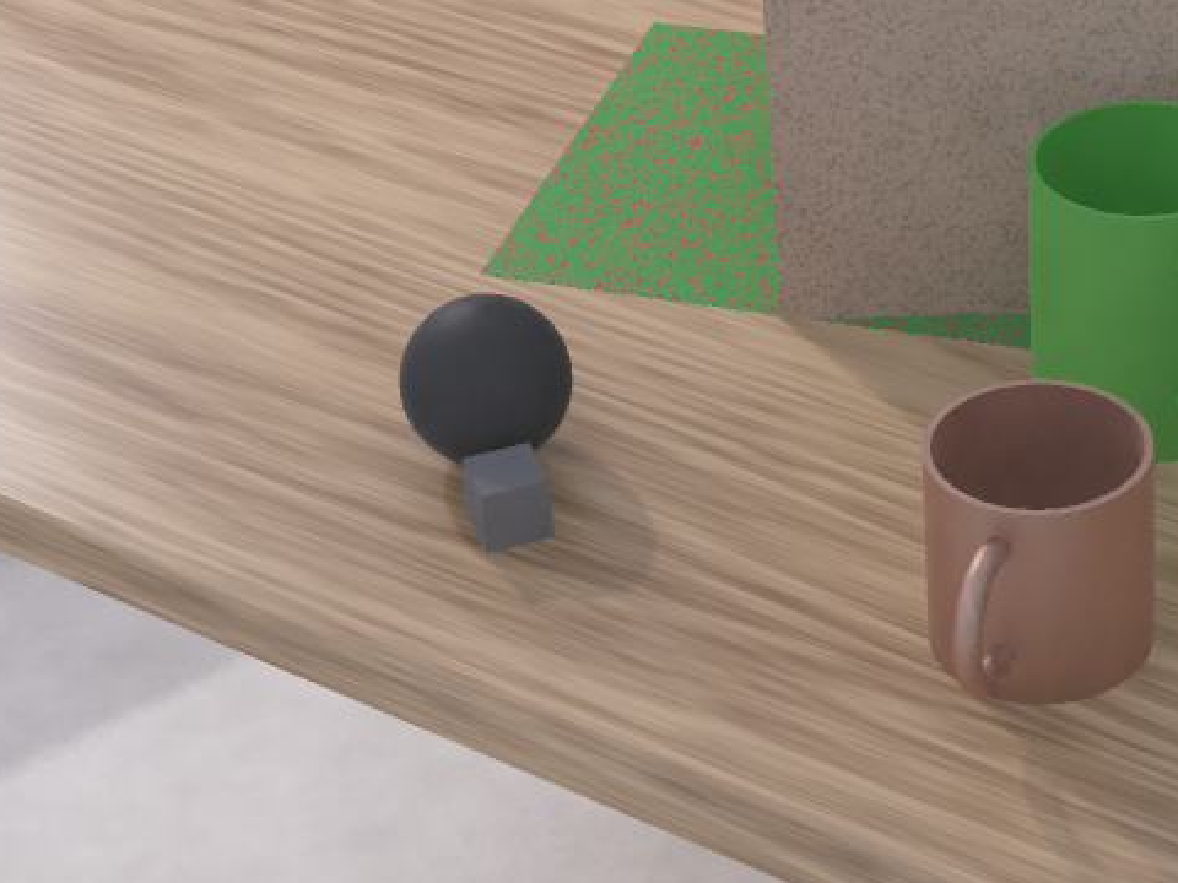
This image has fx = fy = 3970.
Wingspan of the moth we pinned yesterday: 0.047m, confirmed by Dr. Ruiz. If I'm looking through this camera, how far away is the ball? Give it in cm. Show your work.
True size: about 6.5 cm
Opposite edges: (401, 392), (570, 359)
Apparent size = sqrt((570 - 401)^2 + (392 - 359)^2) = 172 px
Depth = focal length * true size / apparent size = 3970 * 6.5 / 172 = 150.0 cm
